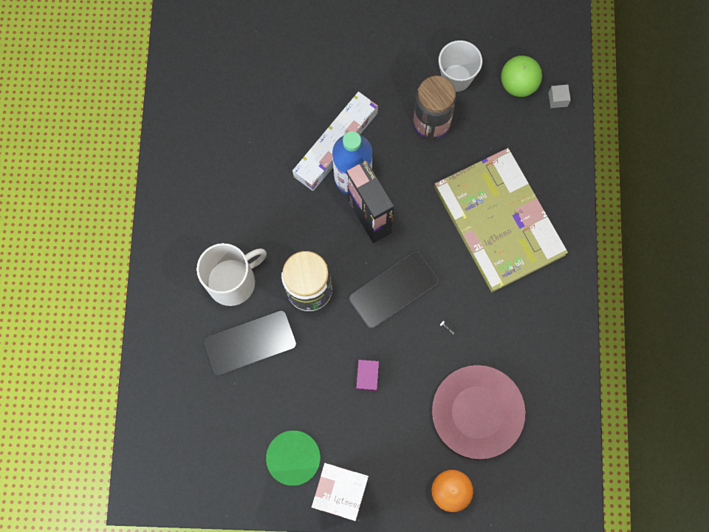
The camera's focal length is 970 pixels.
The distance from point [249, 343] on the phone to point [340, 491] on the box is 0.36 m.
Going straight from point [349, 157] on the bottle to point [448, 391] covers 0.44 m.
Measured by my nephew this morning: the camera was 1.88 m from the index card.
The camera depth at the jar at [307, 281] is 1.62 m.
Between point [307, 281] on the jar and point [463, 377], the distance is 0.33 m.
